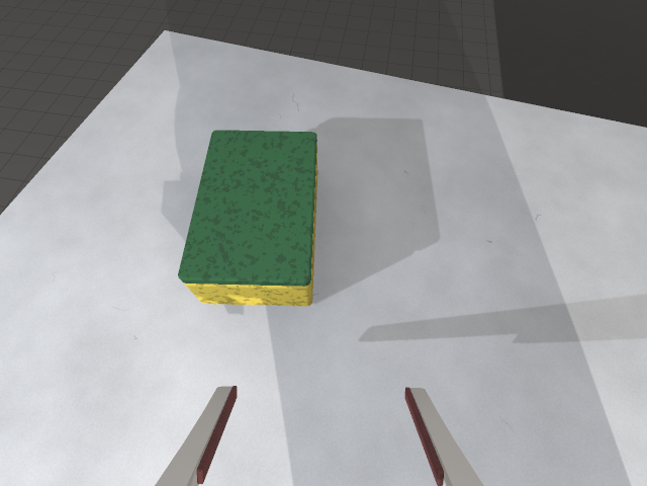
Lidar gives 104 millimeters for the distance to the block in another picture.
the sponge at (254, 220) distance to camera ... 172 millimeters
